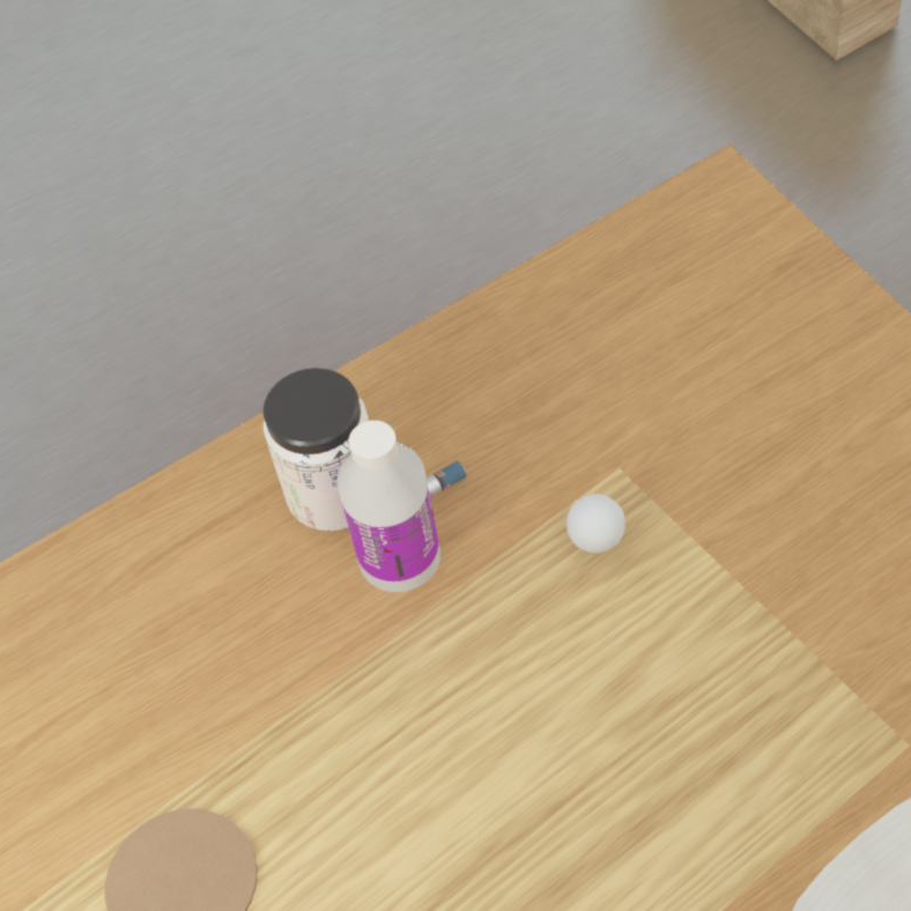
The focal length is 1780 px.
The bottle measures 6 centimetres across.
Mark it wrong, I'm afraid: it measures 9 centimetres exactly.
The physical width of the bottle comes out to 9 centimetres.
